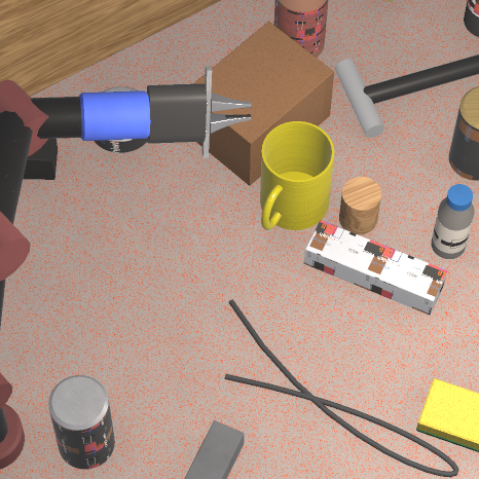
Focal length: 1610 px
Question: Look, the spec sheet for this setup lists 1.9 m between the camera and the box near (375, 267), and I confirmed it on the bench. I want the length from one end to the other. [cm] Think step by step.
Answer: Depth = 190.0 cm (given)
Edge pixels: (309, 241), (439, 293)
Size in pixels = √((439 − 309)² + (293 − 241)²) = 140 px
Real size = depth × size in pixels ÷ focal length = 190.0 × 140 ÷ 1610 = 16.5 cm
